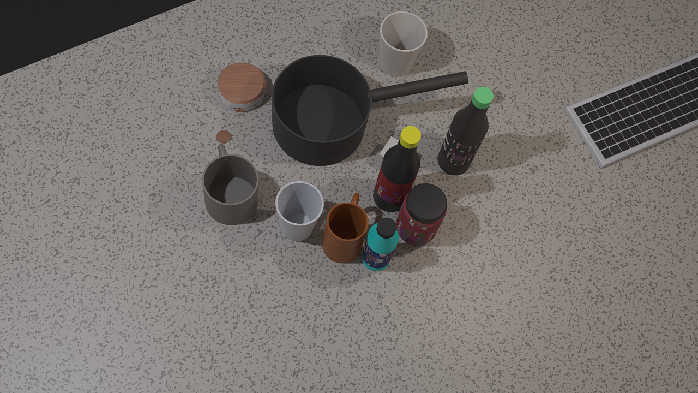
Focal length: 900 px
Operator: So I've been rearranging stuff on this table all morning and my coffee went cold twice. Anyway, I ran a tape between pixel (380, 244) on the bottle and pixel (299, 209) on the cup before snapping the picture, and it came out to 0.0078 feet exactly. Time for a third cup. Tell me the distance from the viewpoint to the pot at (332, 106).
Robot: 5.3 feet
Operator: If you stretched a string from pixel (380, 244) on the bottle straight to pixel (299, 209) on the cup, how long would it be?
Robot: That 0.0078 feet doesn't fit this picture. I'd estimate 0.6 feet.
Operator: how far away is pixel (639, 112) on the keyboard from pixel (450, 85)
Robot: 1.3 feet
